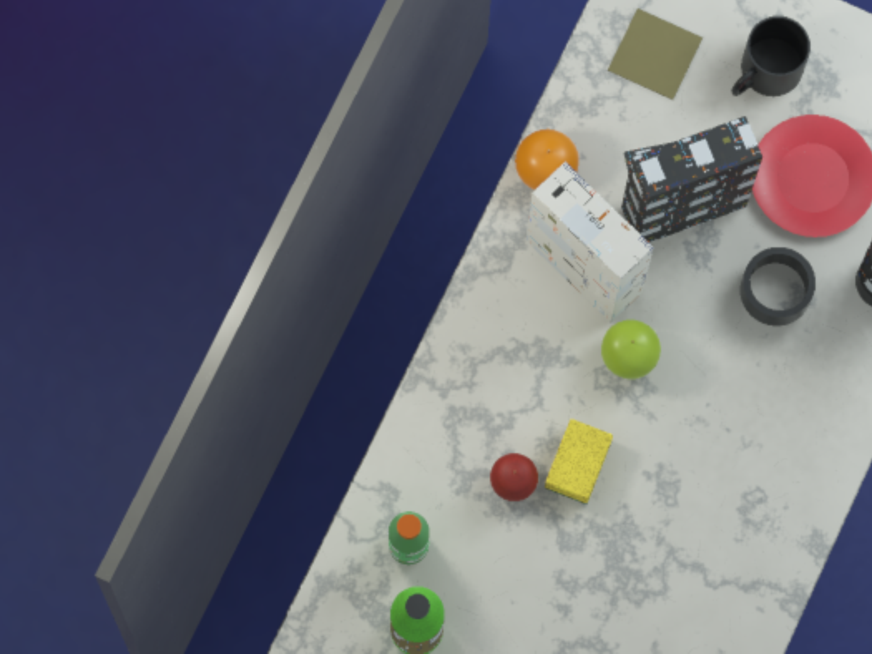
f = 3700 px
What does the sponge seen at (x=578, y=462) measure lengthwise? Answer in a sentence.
The longest visible dimension of the sponge seen at (x=578, y=462) is 0.1 metres.
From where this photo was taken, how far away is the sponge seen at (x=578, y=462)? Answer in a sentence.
The range from the camera to the sponge seen at (x=578, y=462) is 4.75 metres.
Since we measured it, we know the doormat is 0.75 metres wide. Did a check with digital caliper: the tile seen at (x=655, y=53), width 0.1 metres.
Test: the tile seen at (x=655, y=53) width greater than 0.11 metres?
no
